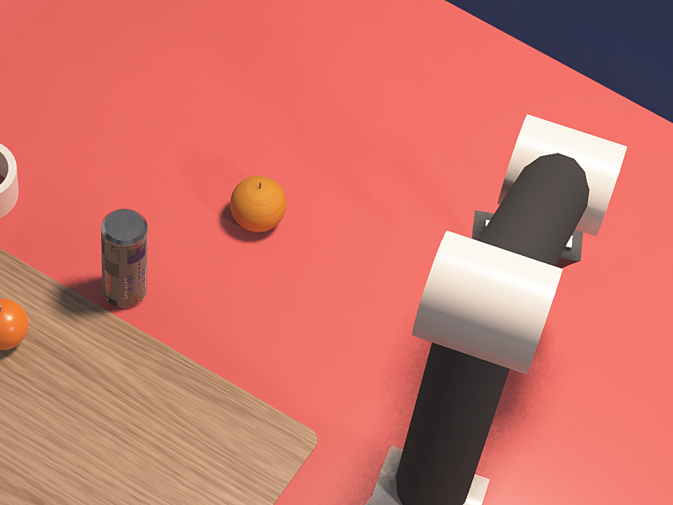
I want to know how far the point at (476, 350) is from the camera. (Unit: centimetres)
Around 158 centimeters
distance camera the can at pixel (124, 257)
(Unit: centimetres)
Around 201 centimeters
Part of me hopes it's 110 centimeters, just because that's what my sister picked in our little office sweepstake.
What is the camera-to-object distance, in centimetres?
Around 201 centimeters
